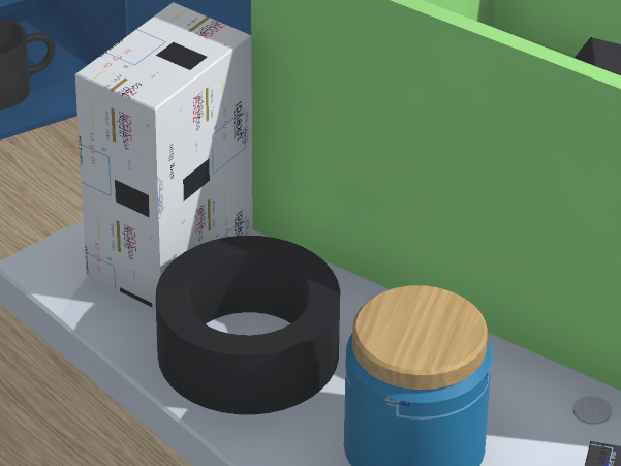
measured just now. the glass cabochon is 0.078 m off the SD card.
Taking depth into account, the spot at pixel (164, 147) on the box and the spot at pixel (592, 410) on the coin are 0.3 m apart.
